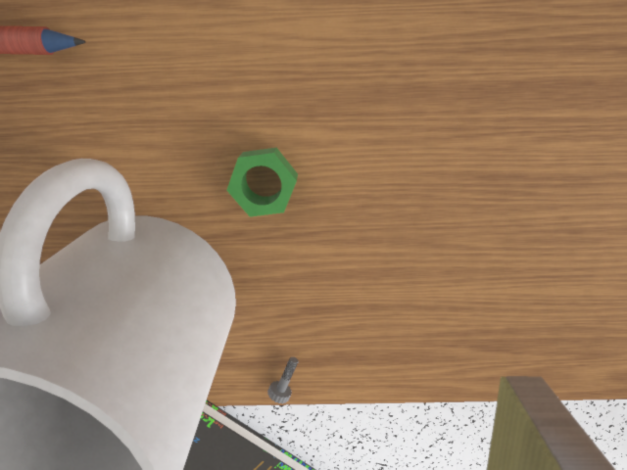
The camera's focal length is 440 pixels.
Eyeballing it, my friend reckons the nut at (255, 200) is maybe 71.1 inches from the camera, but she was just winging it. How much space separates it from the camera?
approx. 7.5 inches

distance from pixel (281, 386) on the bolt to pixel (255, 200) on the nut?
approx. 3.9 inches

